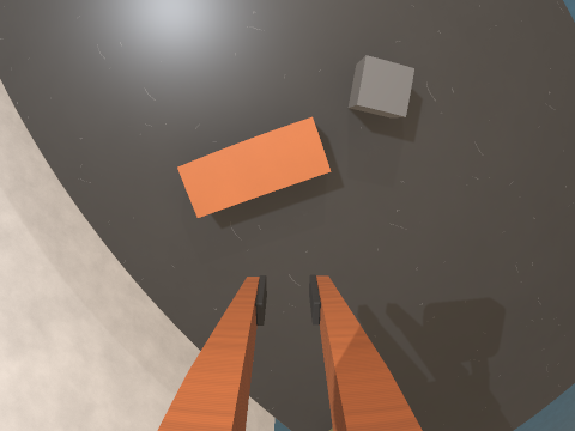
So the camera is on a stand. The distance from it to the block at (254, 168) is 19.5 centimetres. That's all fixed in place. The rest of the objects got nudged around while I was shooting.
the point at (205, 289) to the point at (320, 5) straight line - 21.8 centimetres.
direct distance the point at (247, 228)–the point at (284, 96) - 9.3 centimetres.
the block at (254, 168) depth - 19.5 centimetres.
